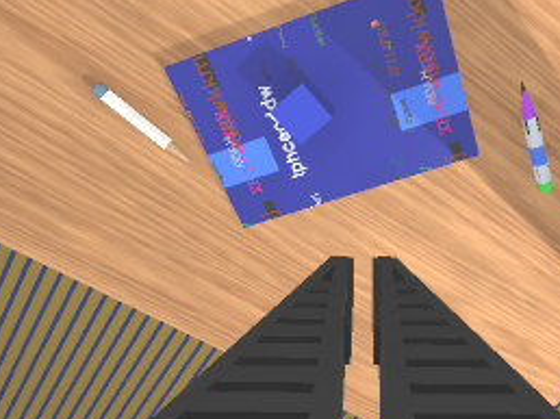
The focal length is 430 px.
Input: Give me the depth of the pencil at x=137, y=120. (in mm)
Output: Looks like 364 mm.
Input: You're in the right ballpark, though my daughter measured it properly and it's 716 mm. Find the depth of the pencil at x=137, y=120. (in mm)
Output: The camera is 716 mm from the pencil at x=137, y=120.
